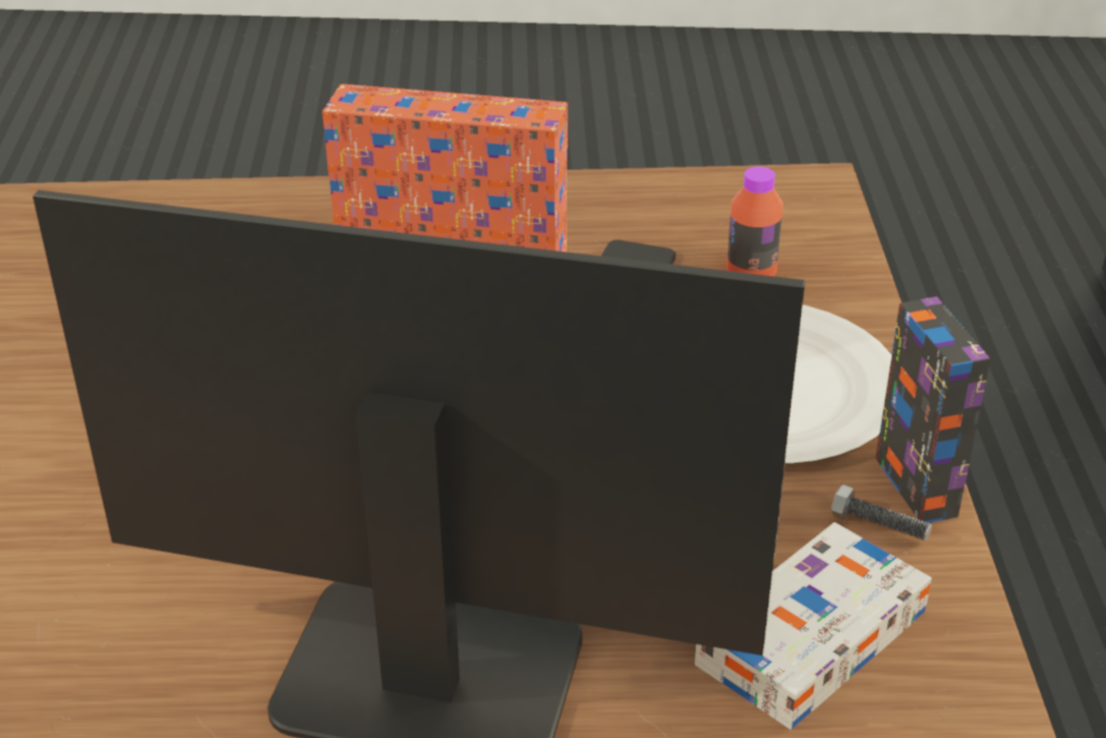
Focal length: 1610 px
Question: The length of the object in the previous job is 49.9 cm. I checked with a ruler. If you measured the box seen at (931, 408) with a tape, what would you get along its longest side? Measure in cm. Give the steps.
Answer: Depth ≈ 135.4 cm
Endpoints: (915, 516), (948, 309)
Size in pixels = √((948 - 915)² + (516 - 309)²) = 210 px
Physical size = depth × size in pixels / focal length = 135.4 × 210 / 1610 = 17.7 cm
